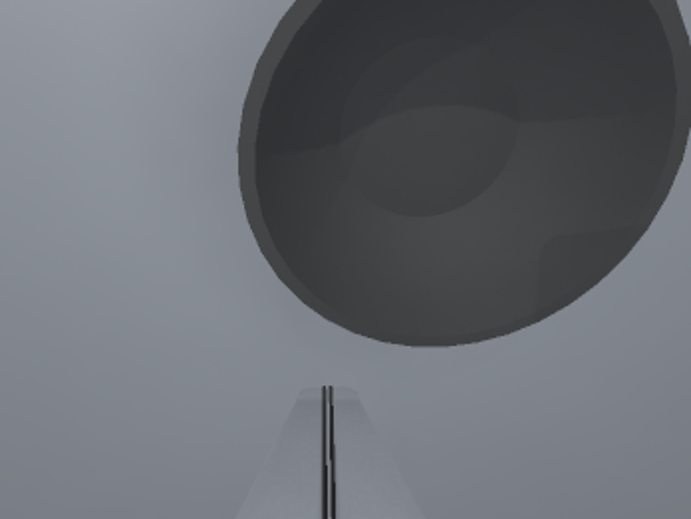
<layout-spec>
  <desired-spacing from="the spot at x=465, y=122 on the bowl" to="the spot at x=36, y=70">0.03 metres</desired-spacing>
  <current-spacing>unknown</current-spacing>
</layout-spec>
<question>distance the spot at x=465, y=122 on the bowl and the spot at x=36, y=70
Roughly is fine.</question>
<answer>Around 0.1 metres</answer>
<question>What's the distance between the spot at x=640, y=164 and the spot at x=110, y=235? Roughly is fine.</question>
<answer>Around 0.12 metres</answer>
